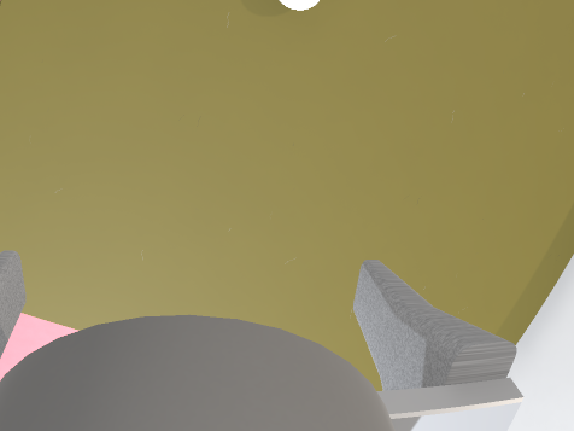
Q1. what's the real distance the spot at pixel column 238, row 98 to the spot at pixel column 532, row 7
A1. 302mm

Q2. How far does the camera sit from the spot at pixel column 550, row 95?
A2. 482mm

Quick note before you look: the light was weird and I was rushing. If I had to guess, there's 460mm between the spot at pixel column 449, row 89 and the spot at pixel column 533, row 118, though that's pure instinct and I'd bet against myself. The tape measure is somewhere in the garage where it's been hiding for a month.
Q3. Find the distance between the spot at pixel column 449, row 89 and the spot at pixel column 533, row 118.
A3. 110mm

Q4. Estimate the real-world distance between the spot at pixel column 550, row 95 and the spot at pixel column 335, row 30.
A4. 245mm

